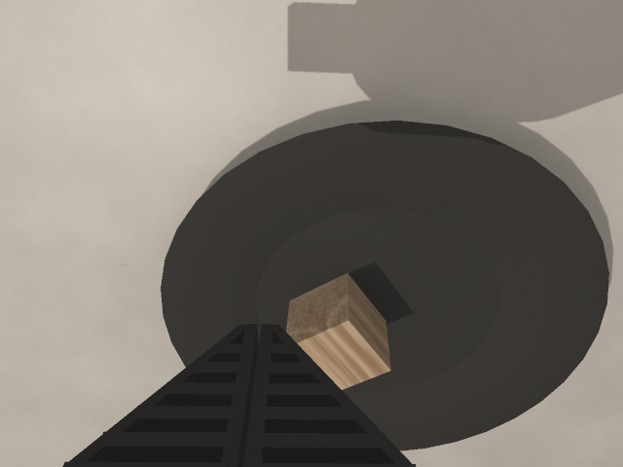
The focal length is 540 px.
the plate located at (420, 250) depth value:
248 mm
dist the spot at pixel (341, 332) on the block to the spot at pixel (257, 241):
55 mm
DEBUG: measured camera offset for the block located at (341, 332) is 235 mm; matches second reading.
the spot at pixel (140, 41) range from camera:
203 mm
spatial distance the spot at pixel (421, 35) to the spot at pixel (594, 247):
117 mm
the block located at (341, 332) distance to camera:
235 mm
